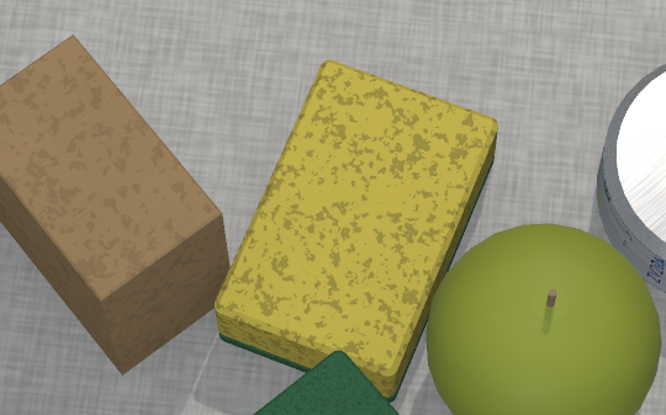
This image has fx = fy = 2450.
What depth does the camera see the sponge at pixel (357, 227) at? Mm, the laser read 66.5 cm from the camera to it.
66.5 cm
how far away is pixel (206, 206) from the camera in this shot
62.9 cm
